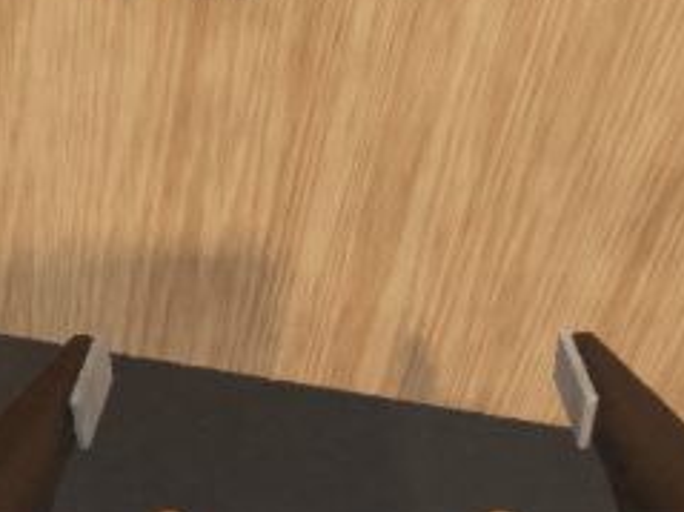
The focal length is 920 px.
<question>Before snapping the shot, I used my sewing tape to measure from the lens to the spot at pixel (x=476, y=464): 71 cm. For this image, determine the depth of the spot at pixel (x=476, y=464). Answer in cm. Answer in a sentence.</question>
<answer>The range from the camera to the spot at pixel (x=476, y=464) is 71 centimeters.</answer>
